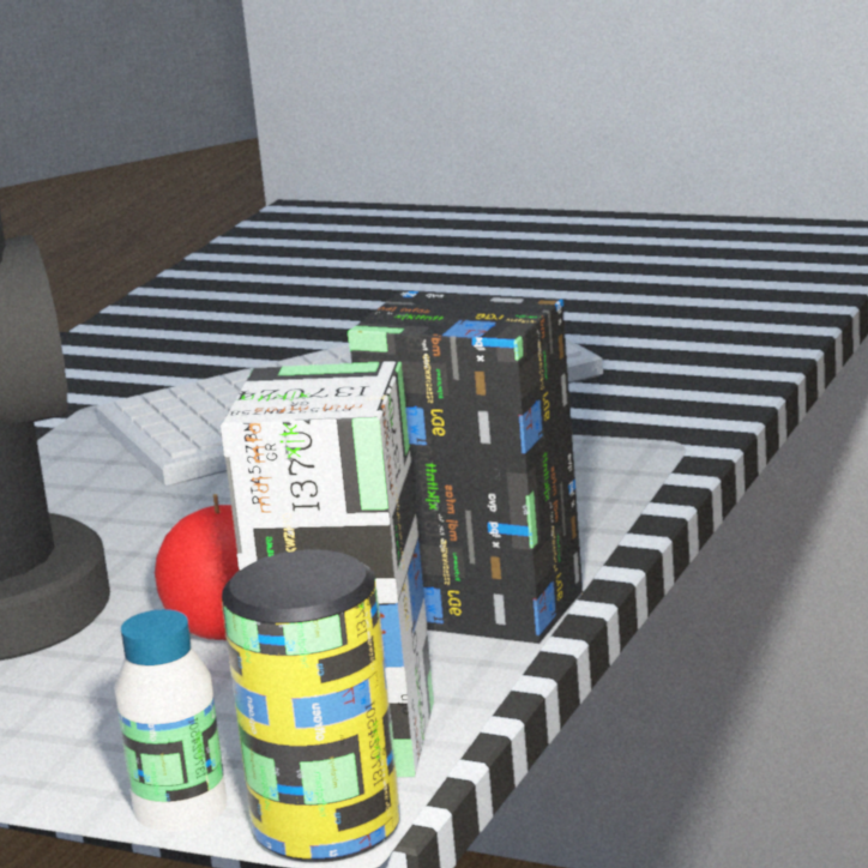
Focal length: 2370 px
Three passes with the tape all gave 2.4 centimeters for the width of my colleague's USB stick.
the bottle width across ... 4.2 centimeters.
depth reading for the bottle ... 103.9 centimeters.
